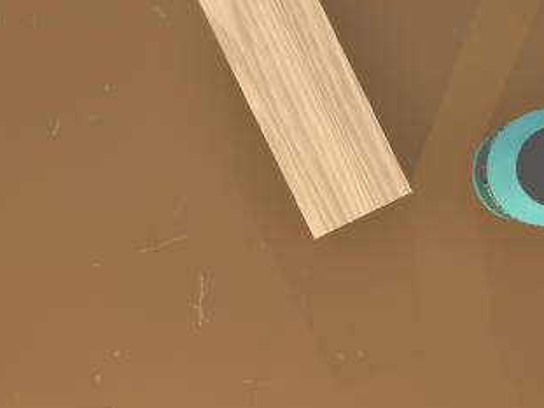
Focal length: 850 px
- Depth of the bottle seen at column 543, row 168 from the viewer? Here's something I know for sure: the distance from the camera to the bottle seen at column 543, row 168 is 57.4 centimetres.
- 57.4 centimetres
